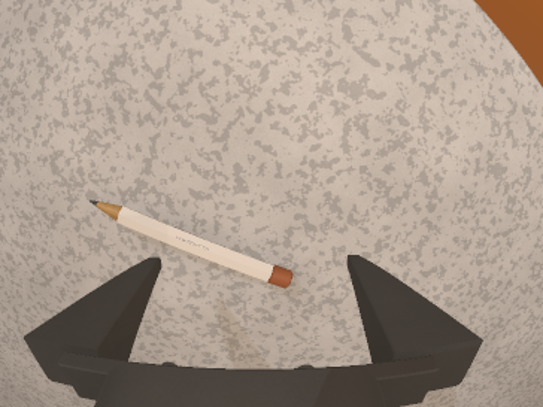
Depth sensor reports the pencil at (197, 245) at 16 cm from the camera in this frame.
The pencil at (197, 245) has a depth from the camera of 16 cm.
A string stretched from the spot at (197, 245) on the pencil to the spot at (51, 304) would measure 13.4 cm.
